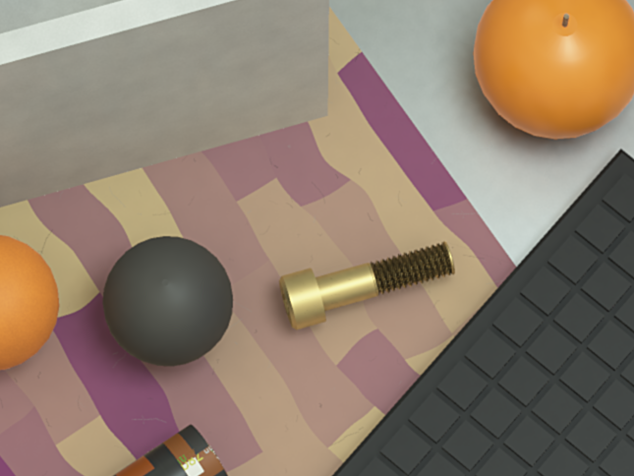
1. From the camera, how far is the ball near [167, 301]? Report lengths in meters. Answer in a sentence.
That's 1.4 metres.
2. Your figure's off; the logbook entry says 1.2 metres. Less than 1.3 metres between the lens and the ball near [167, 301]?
Yes
